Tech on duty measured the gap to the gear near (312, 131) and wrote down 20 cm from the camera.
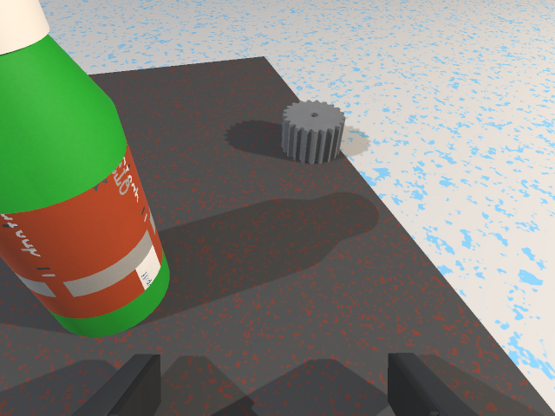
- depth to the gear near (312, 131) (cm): 20
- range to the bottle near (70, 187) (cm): 8.7
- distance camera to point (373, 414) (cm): 11.6
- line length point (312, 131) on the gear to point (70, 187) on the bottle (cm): 14.1
